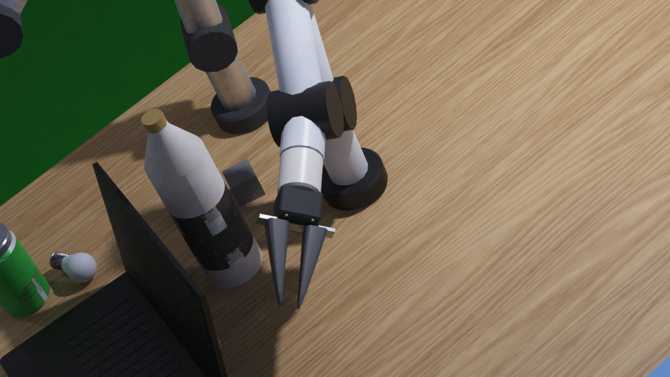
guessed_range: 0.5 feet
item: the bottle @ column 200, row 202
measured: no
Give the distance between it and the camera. It's roughly 7 feet from the lens.
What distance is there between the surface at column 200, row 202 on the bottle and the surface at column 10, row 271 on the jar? It comes to 1.1 feet.
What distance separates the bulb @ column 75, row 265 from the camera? Estimated at 7.6 feet.
